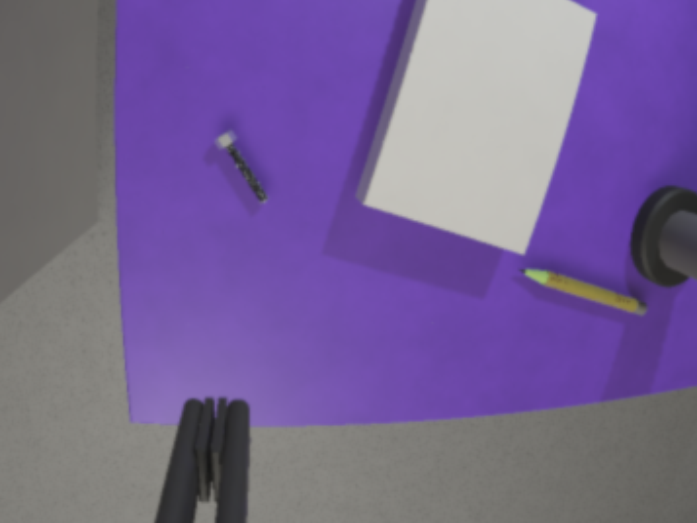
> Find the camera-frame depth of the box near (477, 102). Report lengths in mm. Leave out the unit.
371
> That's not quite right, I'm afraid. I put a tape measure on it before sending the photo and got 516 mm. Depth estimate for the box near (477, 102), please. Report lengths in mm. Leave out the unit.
516
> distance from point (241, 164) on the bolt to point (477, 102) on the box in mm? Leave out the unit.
235
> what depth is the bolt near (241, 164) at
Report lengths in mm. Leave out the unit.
527
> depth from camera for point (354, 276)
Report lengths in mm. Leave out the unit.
590
